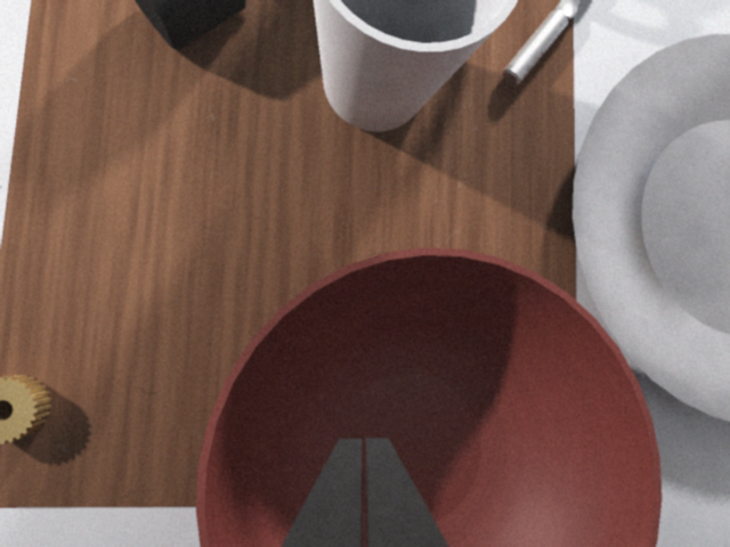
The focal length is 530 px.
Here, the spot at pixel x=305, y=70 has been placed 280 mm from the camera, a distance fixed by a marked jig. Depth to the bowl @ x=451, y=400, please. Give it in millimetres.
266 mm

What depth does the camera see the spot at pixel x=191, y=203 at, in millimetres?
264 mm

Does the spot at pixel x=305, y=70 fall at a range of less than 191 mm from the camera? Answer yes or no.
No

